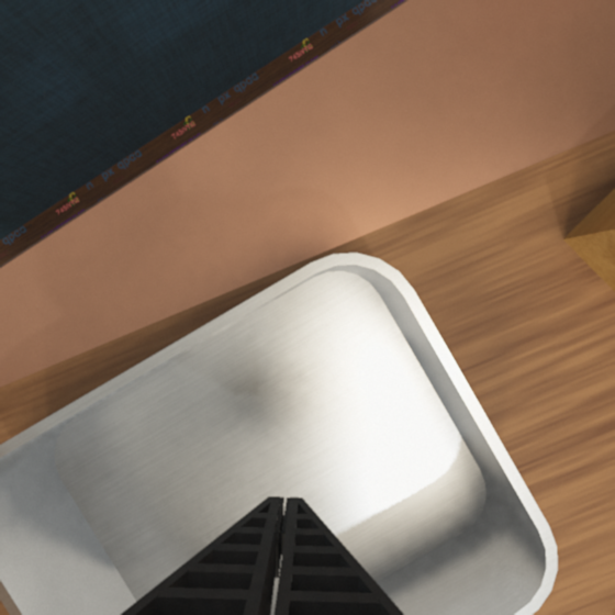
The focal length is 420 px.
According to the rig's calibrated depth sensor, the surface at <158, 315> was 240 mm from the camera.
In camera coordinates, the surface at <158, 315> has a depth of 240 mm.
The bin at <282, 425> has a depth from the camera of 239 mm.
